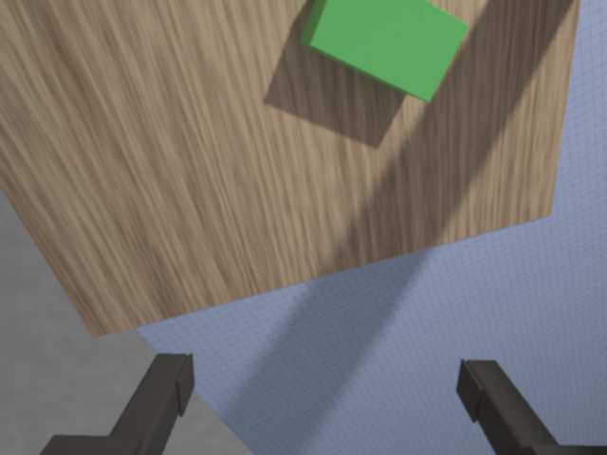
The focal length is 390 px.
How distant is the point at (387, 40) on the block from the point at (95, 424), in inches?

57 inches.

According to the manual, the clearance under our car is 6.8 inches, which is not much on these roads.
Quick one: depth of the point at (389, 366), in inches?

16.9 inches.

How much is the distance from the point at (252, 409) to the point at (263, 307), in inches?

5.4 inches.

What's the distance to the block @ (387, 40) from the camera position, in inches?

9.4 inches.

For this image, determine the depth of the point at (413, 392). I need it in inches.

18.1 inches.

